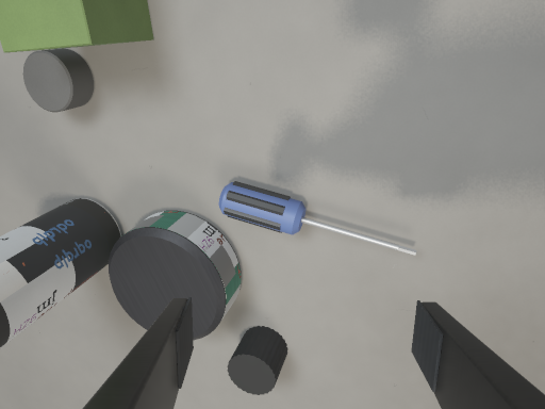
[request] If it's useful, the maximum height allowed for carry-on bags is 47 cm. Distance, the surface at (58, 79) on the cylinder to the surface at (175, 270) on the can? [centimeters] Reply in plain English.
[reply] My estimate is 13.3 cm.
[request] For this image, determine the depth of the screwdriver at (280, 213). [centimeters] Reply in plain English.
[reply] Depth: 24.1 cm.
